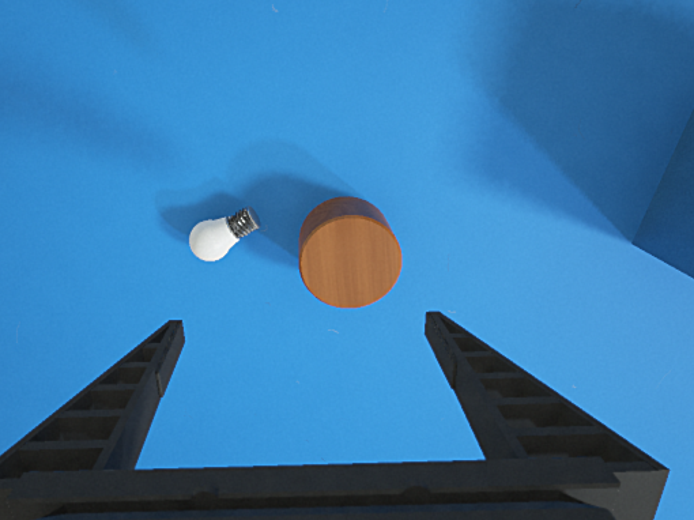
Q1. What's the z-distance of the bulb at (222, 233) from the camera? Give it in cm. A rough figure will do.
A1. 19

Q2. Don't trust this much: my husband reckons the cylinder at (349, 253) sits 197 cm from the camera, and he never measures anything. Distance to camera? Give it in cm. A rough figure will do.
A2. 19

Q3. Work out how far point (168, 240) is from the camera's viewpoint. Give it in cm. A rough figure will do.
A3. 21

